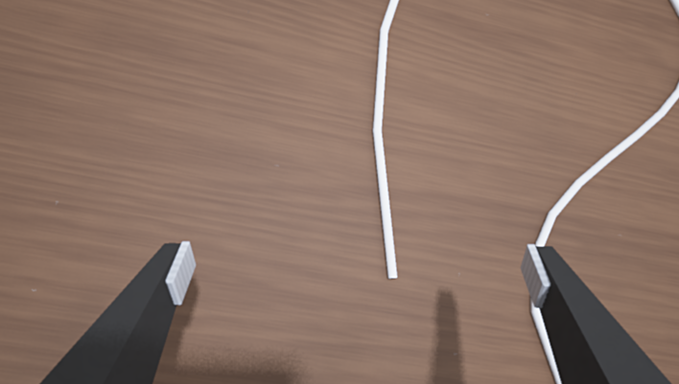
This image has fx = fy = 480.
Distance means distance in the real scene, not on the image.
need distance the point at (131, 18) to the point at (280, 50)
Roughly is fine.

Approx. 6cm.

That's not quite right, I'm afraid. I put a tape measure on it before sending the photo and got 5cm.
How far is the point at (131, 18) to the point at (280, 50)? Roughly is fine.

5cm.

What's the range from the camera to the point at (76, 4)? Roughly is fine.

Approx. 16cm.

